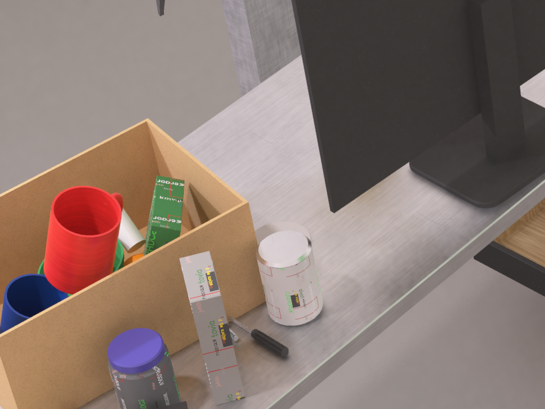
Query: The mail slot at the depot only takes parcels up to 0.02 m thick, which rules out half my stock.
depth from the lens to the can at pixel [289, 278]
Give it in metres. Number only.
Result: 2.65
